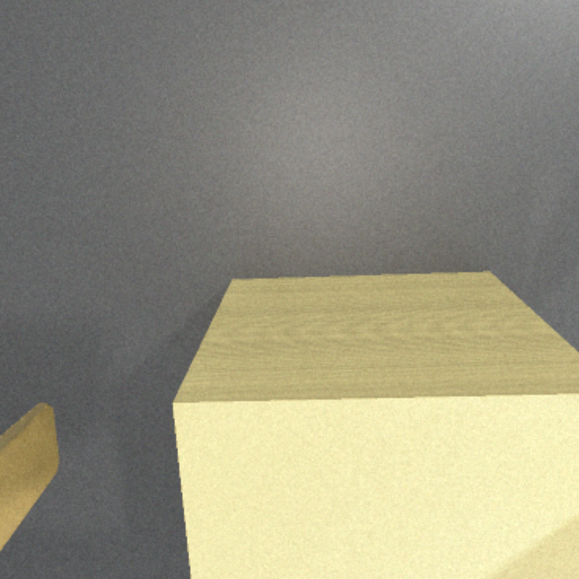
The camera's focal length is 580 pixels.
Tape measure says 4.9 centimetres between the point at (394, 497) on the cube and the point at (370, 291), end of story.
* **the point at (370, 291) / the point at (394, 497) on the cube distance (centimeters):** 4.9
